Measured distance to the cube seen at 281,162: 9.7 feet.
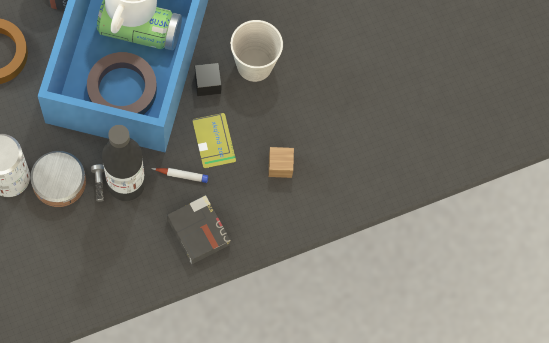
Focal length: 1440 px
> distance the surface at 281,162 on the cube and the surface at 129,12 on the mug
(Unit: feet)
1.4 feet
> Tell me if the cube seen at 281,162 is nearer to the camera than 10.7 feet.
yes
